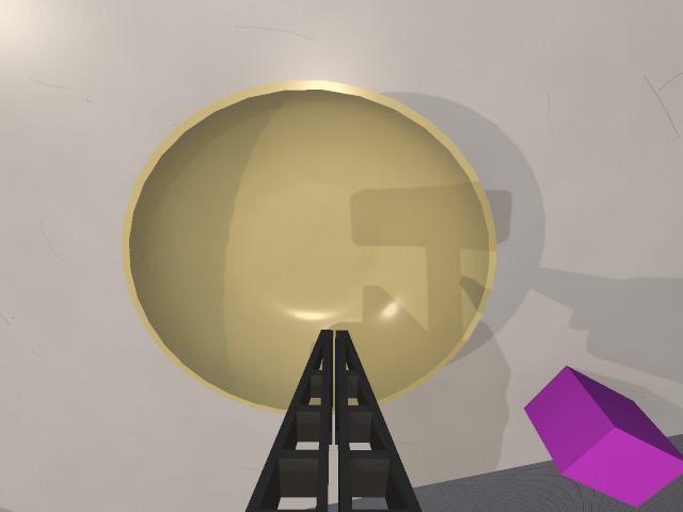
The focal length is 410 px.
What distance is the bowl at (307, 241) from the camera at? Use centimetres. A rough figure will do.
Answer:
It's 21 centimeters away.
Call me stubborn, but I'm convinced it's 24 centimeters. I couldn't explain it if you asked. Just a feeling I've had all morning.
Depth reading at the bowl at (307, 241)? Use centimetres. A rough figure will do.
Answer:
It's about 21 centimeters away.
